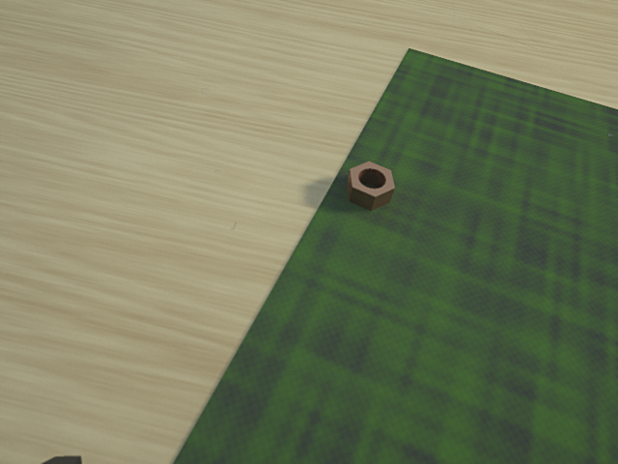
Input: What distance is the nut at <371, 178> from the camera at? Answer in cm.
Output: Its depth is about 16.1 centimetres.
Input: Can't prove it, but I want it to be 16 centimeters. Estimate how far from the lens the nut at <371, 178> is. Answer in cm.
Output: 16.1 centimetres from the camera.
